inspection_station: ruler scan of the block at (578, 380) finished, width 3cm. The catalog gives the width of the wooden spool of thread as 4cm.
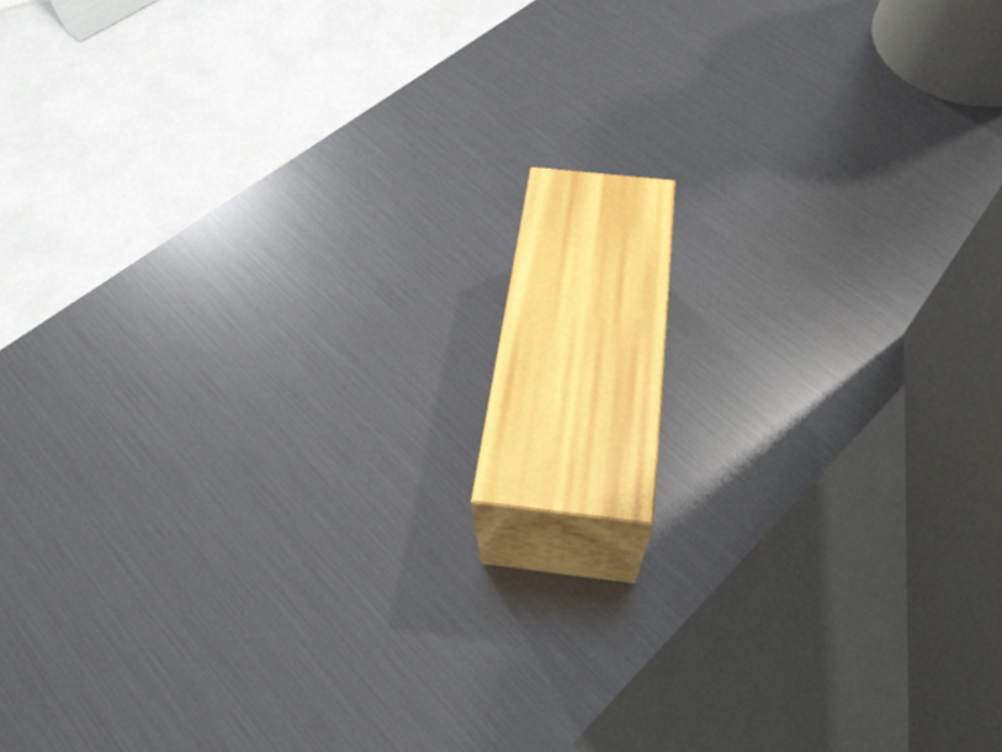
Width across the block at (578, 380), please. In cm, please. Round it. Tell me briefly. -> The physical width of the block at (578, 380) comes out to 3cm.
